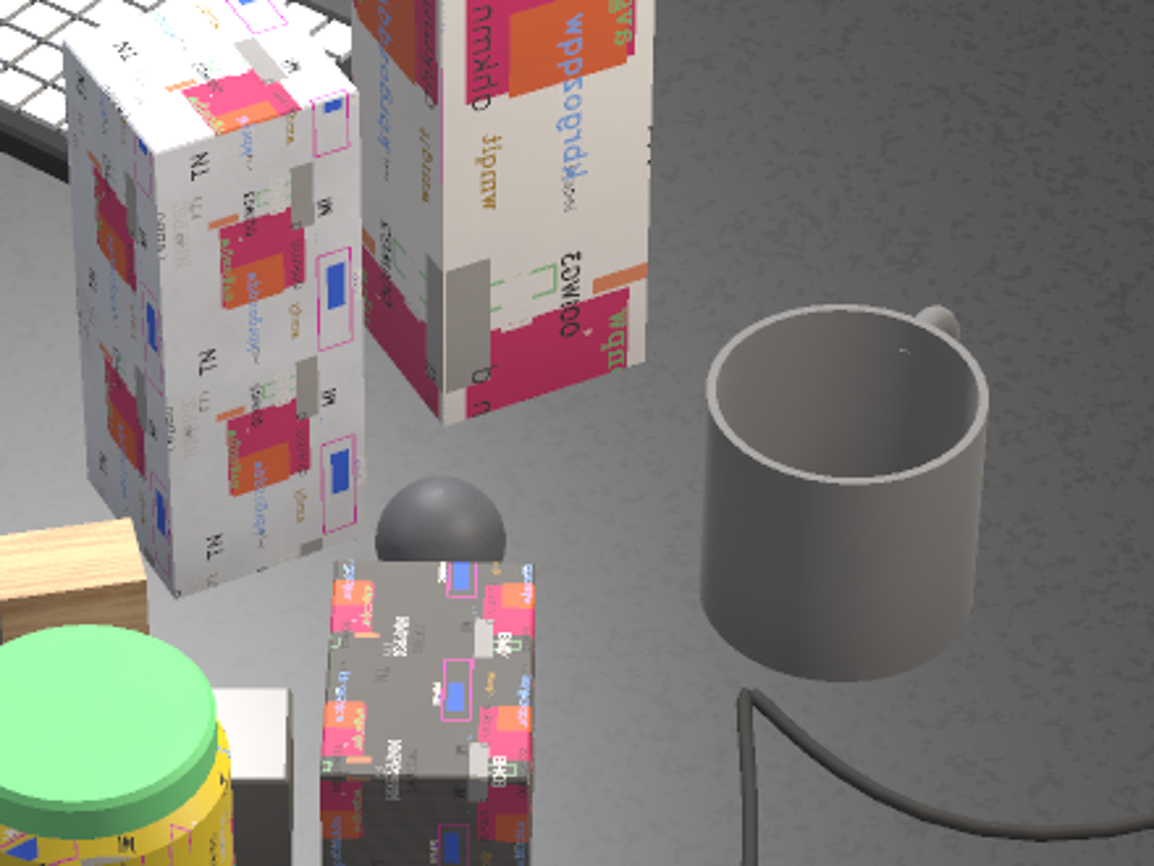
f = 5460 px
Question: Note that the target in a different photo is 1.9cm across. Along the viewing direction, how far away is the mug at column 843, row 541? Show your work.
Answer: Actual span ≈ 8.8 cm
Edges: (705, 488), (980, 498)
Span in the image = sqrt((980 - 705)^2 + (498 - 488)^2) = 275 px
Distance from the camera = focal length * actual span / span in the image = 5460 * 8.8 / 275 = 174.7 cm
